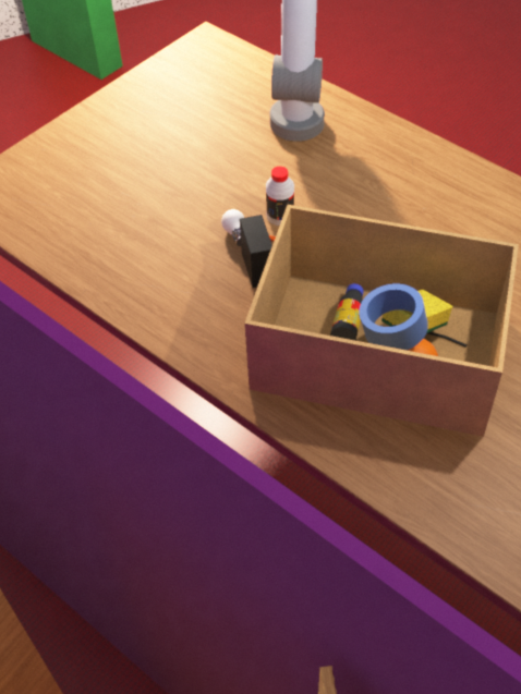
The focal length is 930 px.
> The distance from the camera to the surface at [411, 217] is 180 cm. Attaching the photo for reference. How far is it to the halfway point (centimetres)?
90
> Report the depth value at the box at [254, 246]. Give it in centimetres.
163.5
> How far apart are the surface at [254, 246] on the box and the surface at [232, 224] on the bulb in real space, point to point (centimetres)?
13.2
